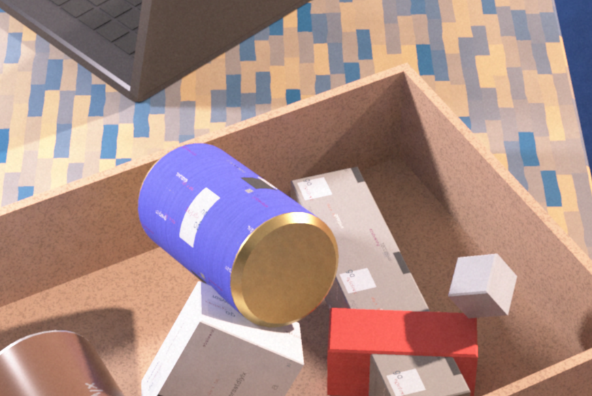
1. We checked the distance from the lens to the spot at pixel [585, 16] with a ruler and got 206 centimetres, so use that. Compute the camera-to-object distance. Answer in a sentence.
The spot at pixel [585, 16] has a depth from the camera of 206 centimetres.
